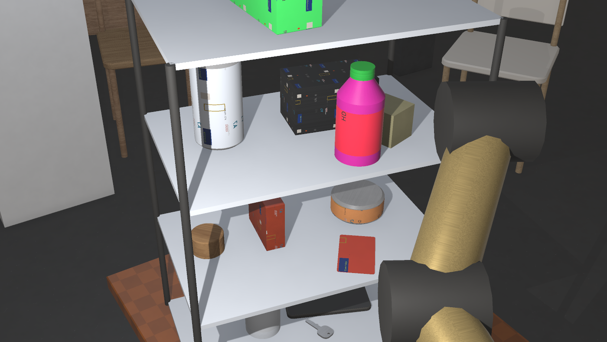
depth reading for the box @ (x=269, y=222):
0.976 metres.
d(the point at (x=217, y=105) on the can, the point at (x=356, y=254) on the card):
0.312 metres.
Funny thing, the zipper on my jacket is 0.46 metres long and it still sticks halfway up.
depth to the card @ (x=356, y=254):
0.997 metres.
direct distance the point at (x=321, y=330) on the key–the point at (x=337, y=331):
0.027 metres.
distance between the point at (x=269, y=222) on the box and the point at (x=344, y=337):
0.261 metres.
